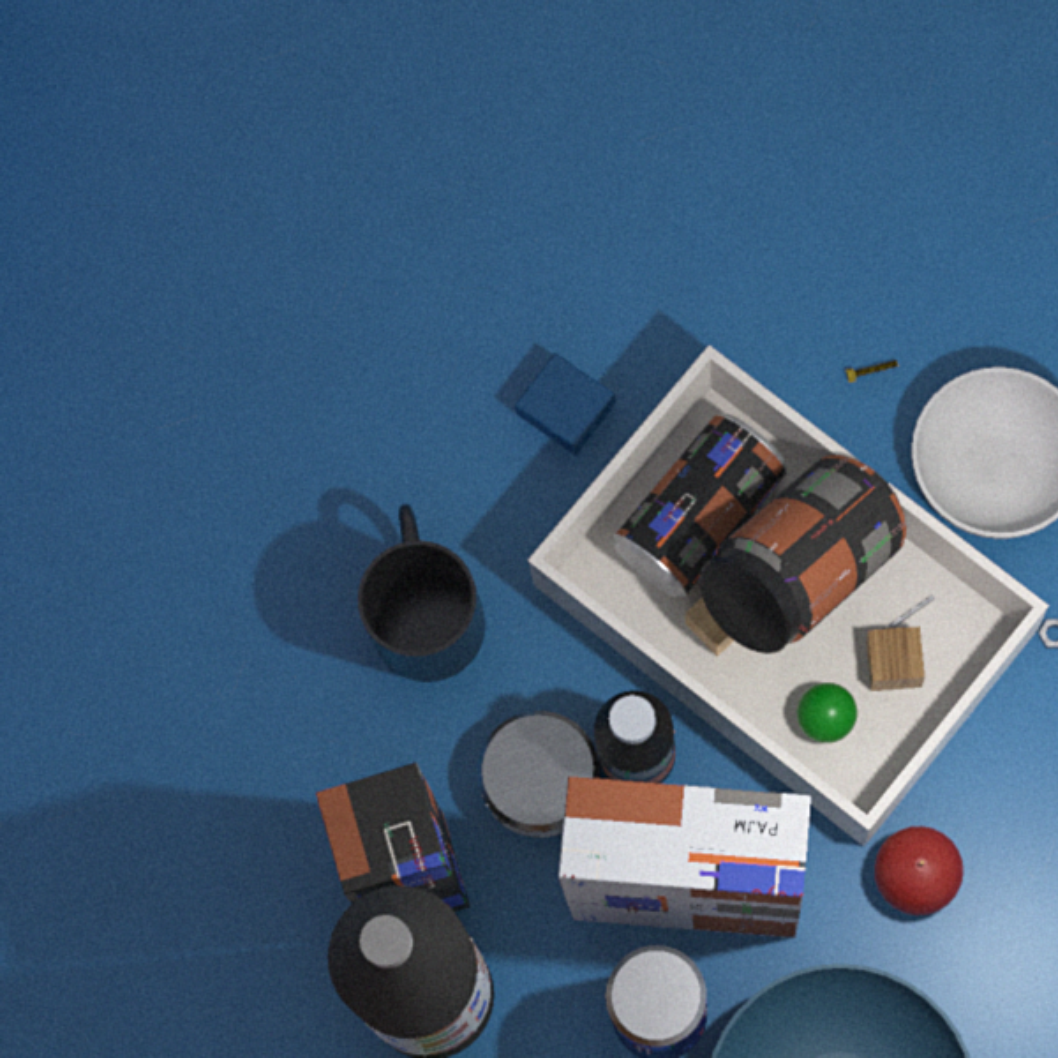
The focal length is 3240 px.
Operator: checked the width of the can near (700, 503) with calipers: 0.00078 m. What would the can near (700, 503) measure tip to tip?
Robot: About 0.13 m.
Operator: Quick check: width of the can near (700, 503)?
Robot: About 0.06 m, going by the photo. Is 0.00078 m a typo?
